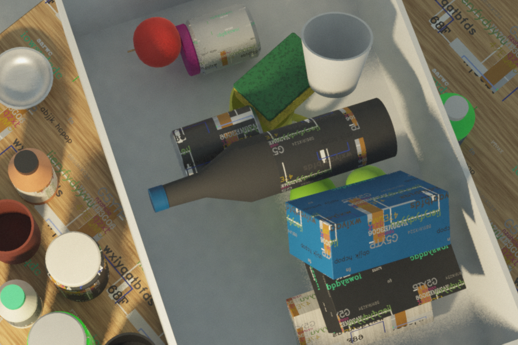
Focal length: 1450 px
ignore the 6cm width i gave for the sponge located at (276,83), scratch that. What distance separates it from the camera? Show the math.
True span ≈ 9.0 cm
Edge pixels: (252, 106), (304, 60)
Span in pixels = √((304 − 252)² + (106 − 60)²) = 69 px
Distance = focal length × true span ÷ span in pixels = 1450 × 9.0 ÷ 69 = 189.1 cm
